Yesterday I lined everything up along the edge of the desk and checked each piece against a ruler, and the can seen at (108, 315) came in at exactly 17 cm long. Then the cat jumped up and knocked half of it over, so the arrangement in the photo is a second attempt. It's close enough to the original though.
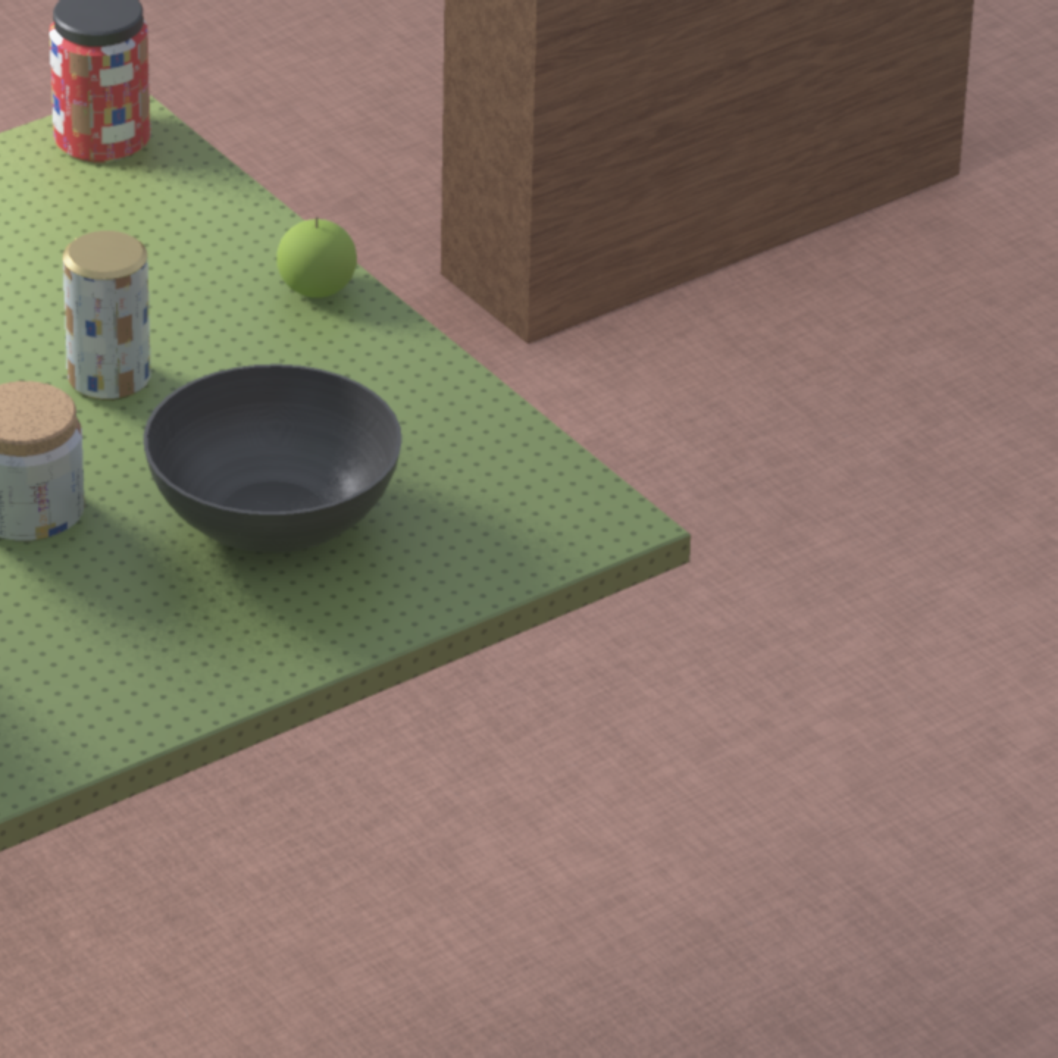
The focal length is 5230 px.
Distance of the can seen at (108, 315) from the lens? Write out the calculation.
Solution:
Physical size = 17.0 cm (as stated)
Endpoints: (104, 231), (109, 398)
Size in the image = sqrt((109 - 104)**2 + (398 - 231)**2) = 167 px
Depth = focal length * physical size / size in the image = 5230 * 17.0 / 167 = 532.4 cm
